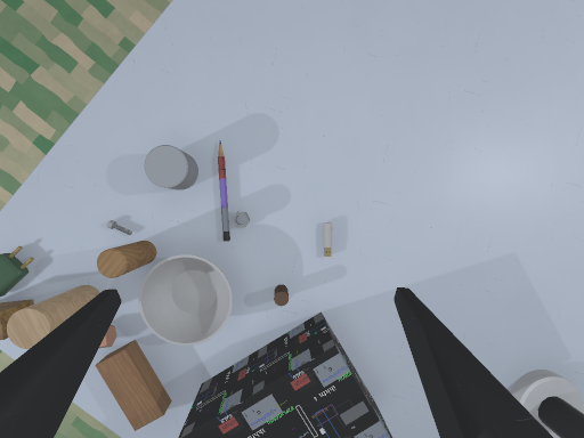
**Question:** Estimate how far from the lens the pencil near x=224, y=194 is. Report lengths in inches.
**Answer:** about 14.3 inches

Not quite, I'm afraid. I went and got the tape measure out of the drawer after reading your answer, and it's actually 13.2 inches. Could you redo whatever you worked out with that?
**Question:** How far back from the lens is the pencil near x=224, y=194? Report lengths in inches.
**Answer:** 13.2 inches

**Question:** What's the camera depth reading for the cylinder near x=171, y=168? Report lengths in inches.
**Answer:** about 11.7 inches

